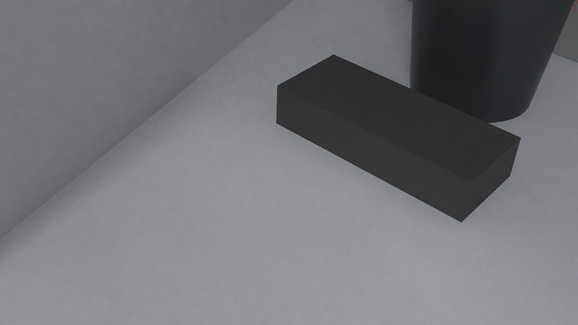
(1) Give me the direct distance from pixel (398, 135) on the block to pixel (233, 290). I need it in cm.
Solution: Roughly 9 centimetres.
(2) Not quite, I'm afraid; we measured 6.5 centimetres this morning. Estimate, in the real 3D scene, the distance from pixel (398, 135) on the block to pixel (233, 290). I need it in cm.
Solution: Straight line: 6.5 centimetres.
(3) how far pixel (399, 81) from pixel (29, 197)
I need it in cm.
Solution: It comes to 13 centimetres.
